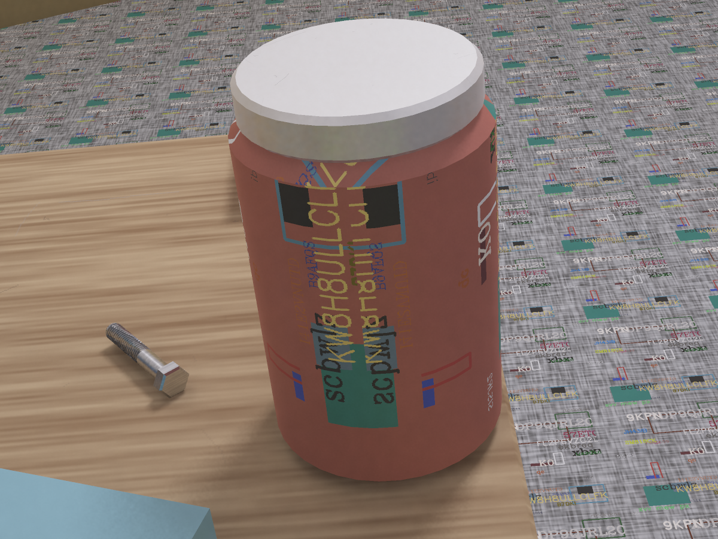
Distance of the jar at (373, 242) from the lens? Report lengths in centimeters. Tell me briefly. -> The camera sees the jar at (373, 242) at a depth of 31.8 cm.
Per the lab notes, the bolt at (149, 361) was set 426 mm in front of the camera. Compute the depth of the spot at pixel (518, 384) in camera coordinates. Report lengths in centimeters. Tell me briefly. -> The spot at pixel (518, 384) is at a depth of 175.4 cm.
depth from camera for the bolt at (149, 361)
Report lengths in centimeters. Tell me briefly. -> In camera coordinates, the bolt at (149, 361) has a depth of 42.6 cm.
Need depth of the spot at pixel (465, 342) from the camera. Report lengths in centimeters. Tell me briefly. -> Along the camera's viewing axis, the spot at pixel (465, 342) is 34.5 cm out.
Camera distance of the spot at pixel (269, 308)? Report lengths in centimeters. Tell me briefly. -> Along the camera's viewing axis, the spot at pixel (269, 308) is 34.6 cm out.
